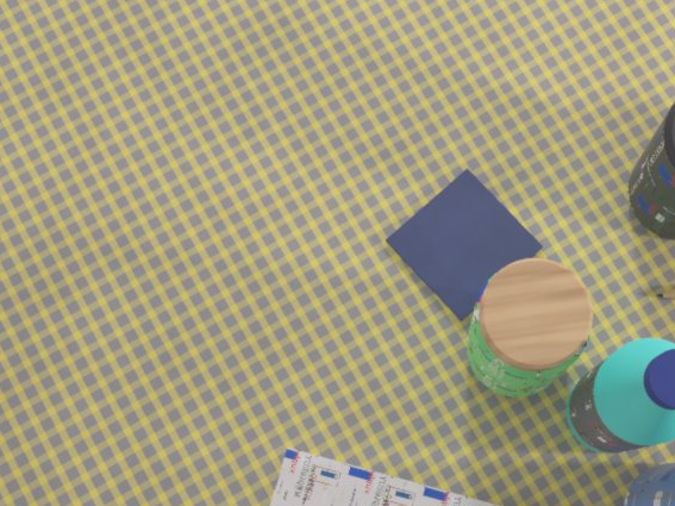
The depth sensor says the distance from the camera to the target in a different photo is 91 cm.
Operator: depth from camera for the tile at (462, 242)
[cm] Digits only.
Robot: 63.4
